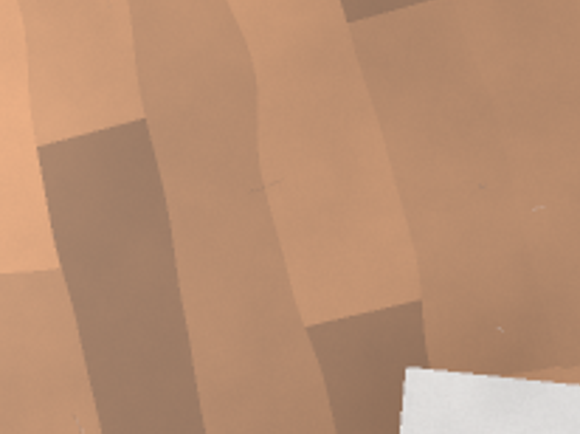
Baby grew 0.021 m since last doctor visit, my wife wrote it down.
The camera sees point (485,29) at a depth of 0.267 m.
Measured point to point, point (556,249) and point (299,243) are 0.071 m apart.
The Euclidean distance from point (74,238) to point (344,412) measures 0.093 m.
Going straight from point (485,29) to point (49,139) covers 0.132 m.
